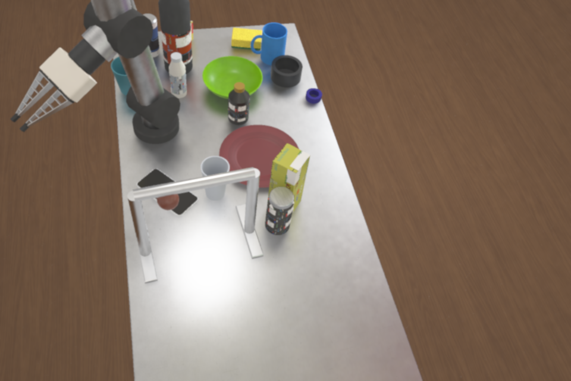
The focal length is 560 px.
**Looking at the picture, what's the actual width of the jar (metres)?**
~0.06 m

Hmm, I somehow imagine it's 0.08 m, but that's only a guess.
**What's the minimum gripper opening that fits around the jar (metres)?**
~0.06 m

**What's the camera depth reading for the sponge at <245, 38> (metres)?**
~1.84 m

